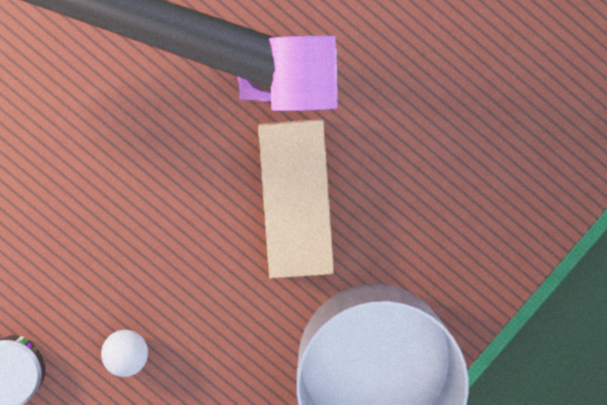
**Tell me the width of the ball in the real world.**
0.05 metres

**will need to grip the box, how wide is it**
0.08 metres

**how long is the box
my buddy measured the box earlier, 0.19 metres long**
0.19 metres

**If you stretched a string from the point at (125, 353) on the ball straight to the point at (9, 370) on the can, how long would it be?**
0.15 metres

